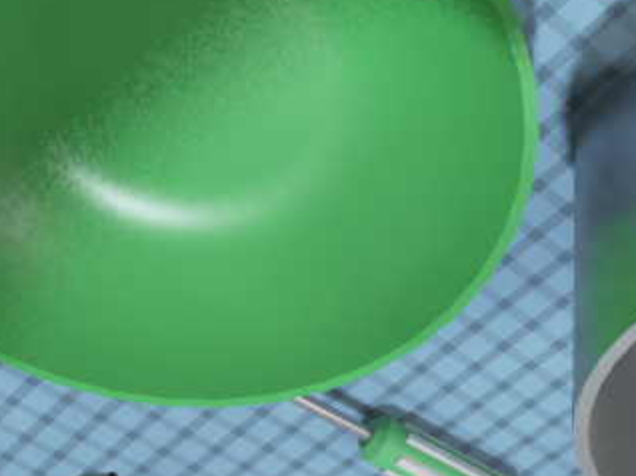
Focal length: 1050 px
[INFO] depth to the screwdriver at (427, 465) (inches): 13
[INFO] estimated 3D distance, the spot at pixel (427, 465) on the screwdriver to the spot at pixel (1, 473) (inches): 5.6
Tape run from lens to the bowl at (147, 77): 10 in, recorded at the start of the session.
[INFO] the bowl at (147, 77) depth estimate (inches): 10
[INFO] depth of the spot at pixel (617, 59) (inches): 9.6
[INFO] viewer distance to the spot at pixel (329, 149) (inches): 10.3
